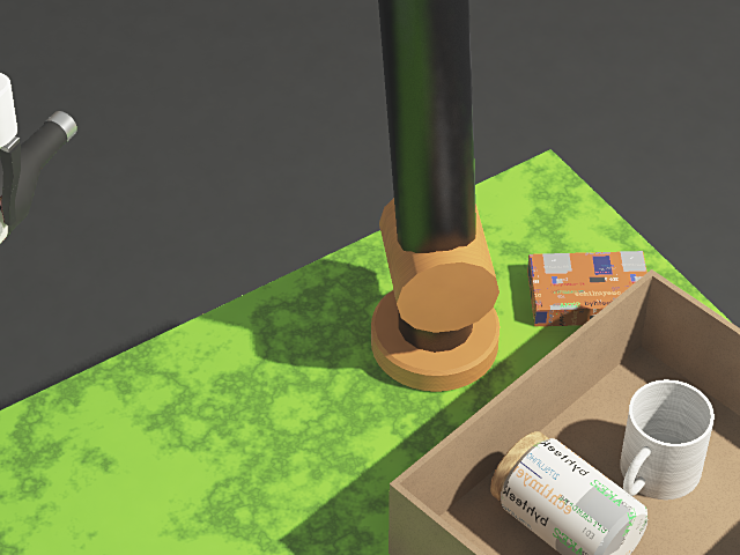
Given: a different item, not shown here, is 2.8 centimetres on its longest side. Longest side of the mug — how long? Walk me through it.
Depth: about 188.8 cm
Edge pixels: (656, 498), (676, 382)
Apparent size = sqrt((676 - 656)^2 + (498 - 382)^2) = 118 px
Focal length: about 1820 px
Actual size = depth * apparent size / focal length = 188.8 * 118 / 1820 = 12.2 cm
